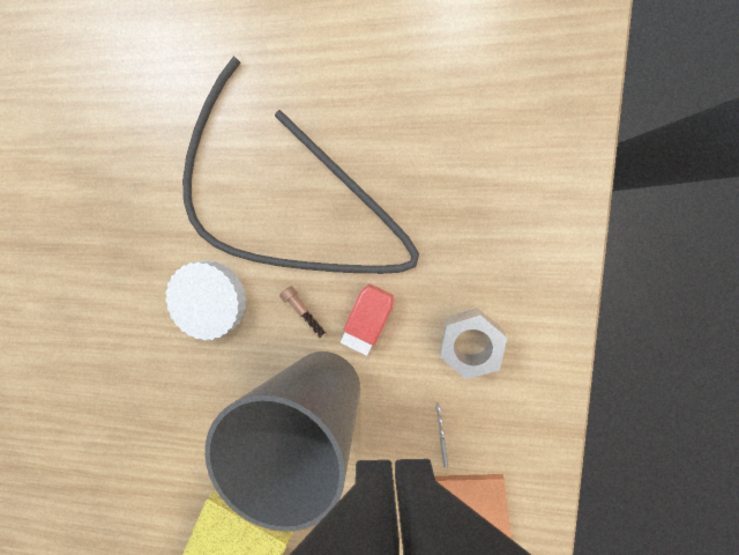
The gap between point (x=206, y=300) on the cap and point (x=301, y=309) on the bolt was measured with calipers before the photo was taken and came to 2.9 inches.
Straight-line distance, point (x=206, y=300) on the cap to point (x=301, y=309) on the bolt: 2.9 inches.
